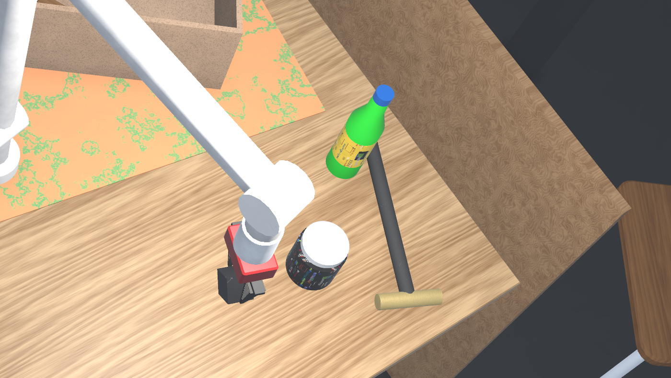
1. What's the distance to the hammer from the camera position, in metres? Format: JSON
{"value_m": 2.19}
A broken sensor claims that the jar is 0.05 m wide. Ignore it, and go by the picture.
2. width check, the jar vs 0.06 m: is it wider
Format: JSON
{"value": true}
